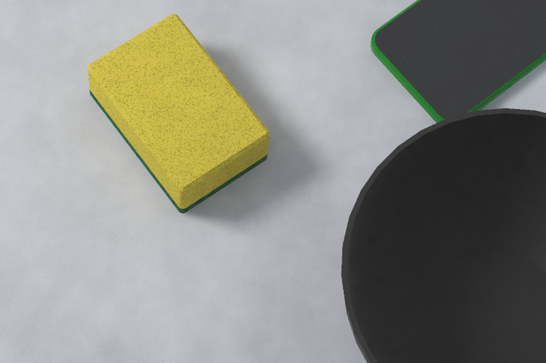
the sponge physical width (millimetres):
67
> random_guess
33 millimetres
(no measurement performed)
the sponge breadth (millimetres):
67
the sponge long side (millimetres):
99
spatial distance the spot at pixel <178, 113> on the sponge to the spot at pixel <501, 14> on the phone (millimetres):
210
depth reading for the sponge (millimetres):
1038
